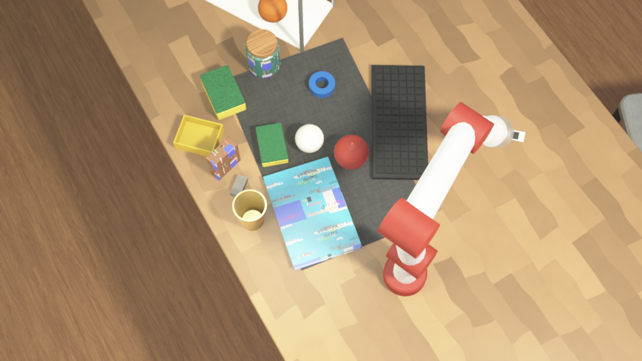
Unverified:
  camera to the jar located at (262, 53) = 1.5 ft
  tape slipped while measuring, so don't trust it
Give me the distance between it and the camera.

About 6.4 ft

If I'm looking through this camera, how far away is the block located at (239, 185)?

About 6.3 ft

